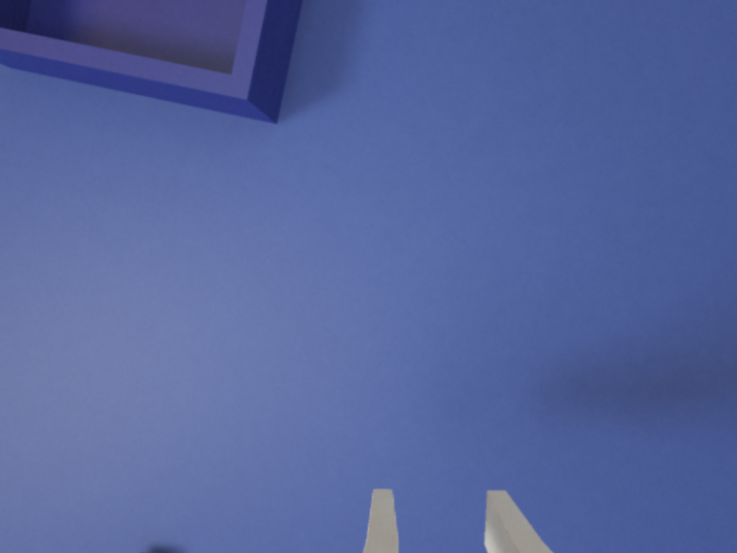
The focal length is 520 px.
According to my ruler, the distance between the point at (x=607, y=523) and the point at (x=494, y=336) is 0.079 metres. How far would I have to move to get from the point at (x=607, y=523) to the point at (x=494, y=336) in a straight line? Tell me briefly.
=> Straight line: 0.079 metres.
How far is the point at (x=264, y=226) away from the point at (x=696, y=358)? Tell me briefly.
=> I get 0.162 metres.
